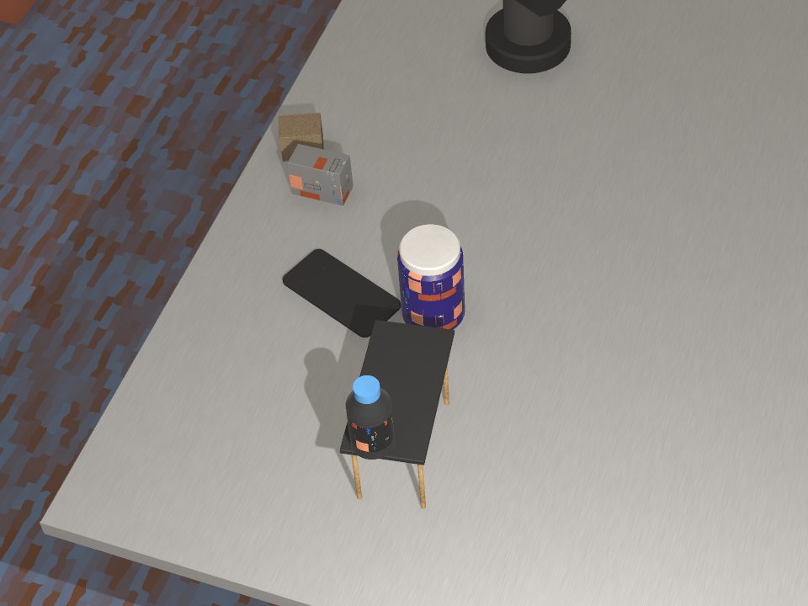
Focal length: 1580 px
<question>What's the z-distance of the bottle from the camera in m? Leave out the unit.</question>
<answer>1.76</answer>
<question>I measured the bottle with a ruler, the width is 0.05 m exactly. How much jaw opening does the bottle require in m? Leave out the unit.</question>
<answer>0.05</answer>
